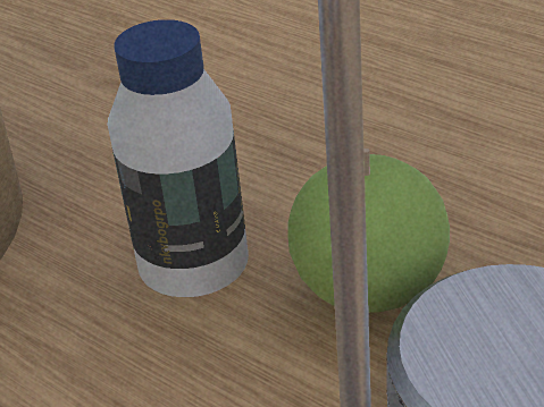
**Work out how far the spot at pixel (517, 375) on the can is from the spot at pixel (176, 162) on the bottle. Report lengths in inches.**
5.4 inches

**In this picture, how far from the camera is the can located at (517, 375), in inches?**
12.3 inches

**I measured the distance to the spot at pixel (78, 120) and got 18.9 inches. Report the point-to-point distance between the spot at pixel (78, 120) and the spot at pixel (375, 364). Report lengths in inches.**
8.1 inches

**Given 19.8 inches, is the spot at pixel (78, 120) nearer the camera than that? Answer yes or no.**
Yes

